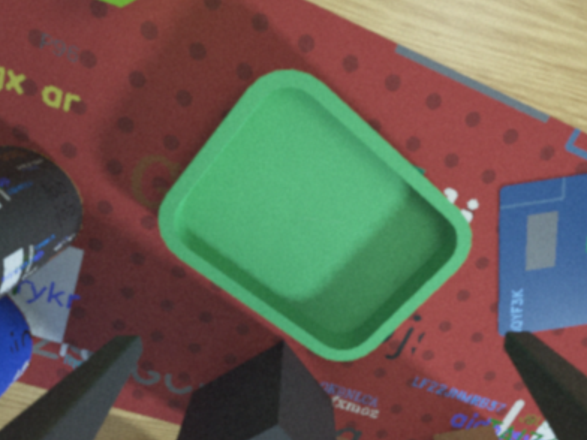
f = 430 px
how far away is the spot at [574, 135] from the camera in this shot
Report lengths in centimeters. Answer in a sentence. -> Its depth is about 19.1 centimeters.
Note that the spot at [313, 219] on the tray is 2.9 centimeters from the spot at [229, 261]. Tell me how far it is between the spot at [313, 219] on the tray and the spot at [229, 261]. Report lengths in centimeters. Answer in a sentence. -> No need to estimate: it's 2.9 centimeters.
